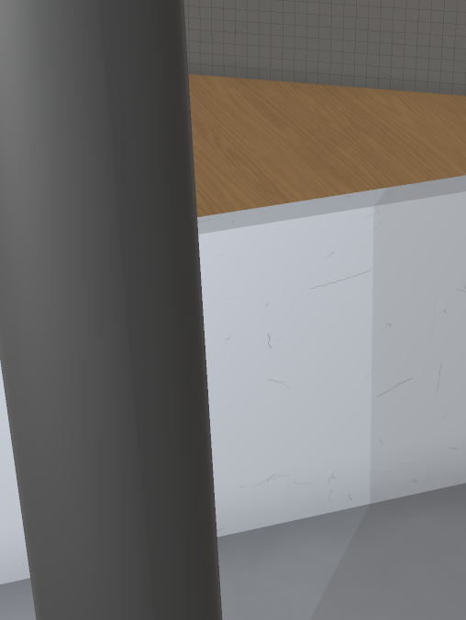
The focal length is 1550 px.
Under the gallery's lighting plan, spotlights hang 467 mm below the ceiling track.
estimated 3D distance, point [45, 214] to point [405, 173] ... 2814 mm
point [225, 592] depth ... 854 mm
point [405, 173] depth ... 3168 mm
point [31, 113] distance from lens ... 380 mm
